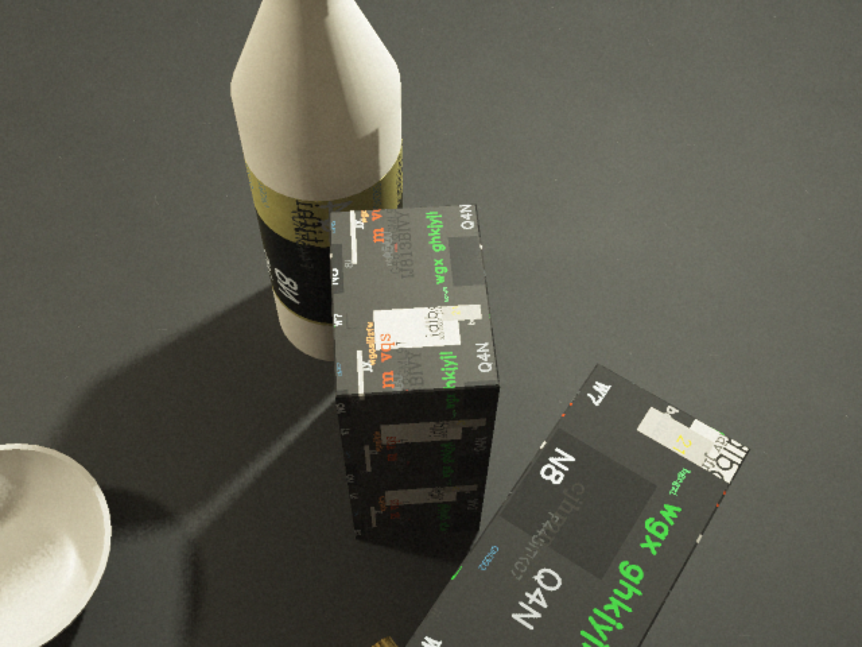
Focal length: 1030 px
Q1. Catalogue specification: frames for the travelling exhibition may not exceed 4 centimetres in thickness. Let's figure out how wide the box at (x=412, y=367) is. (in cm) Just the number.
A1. 6.5

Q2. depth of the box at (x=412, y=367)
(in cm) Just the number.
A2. 41.4

